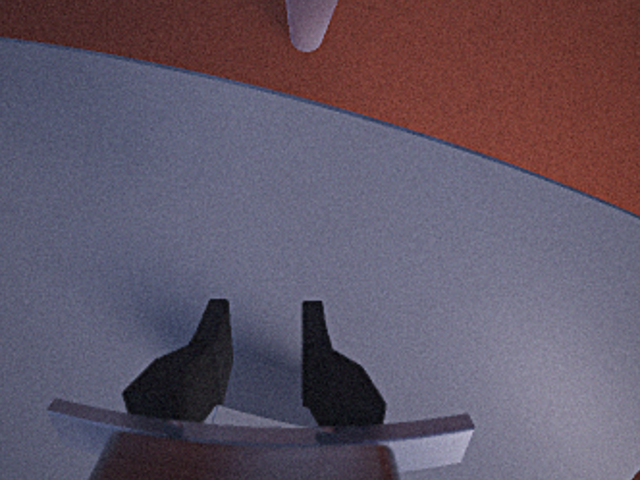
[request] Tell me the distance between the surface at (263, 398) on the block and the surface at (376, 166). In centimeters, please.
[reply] 12.4
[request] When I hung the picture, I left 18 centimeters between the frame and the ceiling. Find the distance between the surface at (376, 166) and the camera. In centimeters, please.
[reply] 17.2
